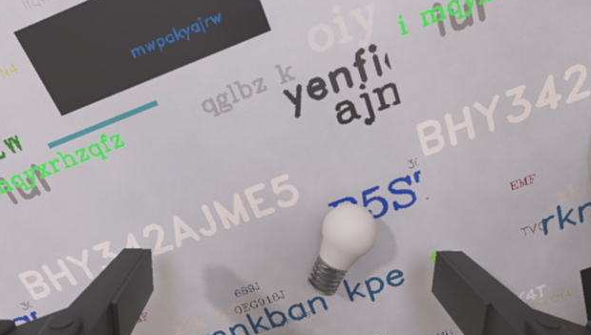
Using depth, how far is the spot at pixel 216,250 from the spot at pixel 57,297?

About 2.6 inches

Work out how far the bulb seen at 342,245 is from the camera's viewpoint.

About 5.5 inches

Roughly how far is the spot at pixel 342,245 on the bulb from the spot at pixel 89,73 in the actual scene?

About 4 inches

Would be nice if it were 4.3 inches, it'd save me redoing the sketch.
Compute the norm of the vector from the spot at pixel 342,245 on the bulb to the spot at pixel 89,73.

About 4 inches

